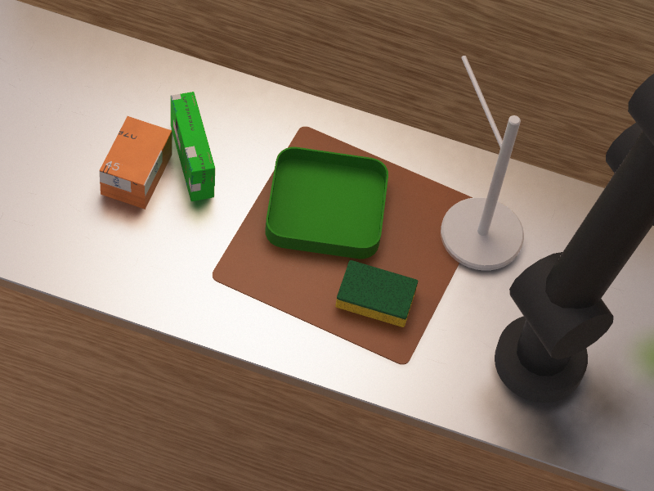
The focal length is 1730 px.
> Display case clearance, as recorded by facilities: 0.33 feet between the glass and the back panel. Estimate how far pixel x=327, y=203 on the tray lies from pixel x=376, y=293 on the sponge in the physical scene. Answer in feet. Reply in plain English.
Close to 0.7 feet.
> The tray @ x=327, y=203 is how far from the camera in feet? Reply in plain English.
I'd estimate 9.3 feet.
